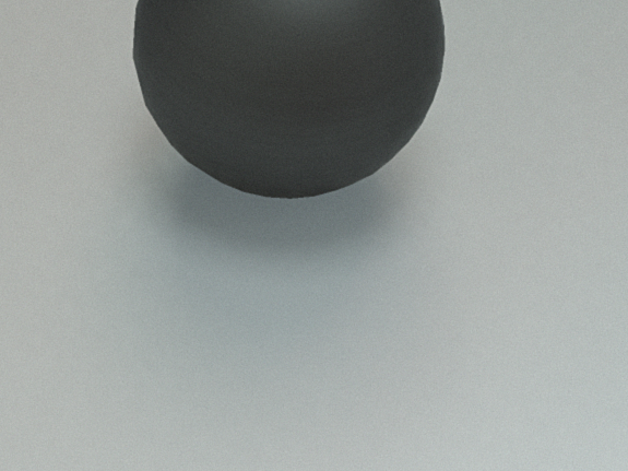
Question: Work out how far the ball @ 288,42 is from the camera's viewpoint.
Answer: About 51.9cm

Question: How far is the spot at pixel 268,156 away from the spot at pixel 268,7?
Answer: About 2.3cm

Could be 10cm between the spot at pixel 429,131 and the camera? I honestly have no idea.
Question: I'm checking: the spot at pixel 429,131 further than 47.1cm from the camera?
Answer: Yes

